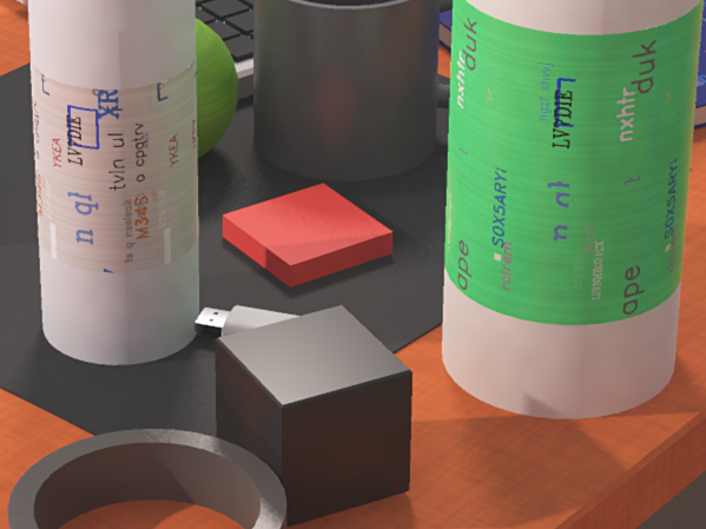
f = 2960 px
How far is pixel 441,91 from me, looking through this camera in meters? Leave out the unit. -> 1.262
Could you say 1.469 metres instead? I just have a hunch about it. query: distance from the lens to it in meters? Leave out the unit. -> 1.262
